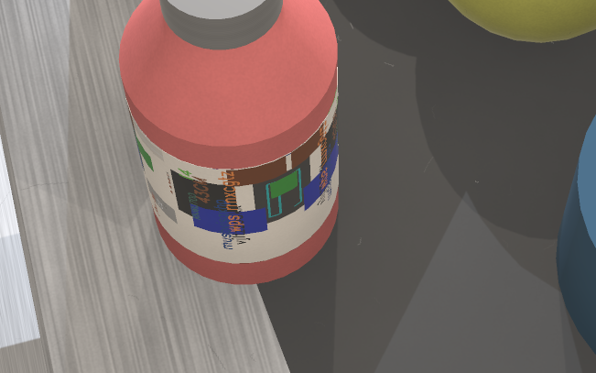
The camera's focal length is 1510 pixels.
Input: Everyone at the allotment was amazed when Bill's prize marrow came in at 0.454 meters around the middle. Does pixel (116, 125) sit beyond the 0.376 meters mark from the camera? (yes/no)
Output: Yes
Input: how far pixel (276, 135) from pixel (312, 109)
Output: 0.012 meters
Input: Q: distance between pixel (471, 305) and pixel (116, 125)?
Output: 0.125 meters
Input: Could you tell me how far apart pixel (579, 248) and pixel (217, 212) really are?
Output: 0.1 meters
